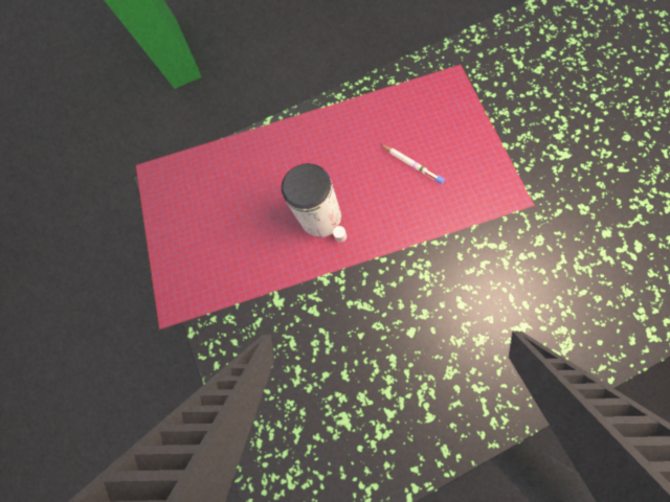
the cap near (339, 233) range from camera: 51.3 centimetres
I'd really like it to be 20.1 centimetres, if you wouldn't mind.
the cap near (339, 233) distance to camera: 51.3 centimetres
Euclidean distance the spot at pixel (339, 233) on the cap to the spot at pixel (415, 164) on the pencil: 17.5 centimetres
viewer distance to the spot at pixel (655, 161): 49.8 centimetres
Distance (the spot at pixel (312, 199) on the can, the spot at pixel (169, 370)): 126.7 centimetres
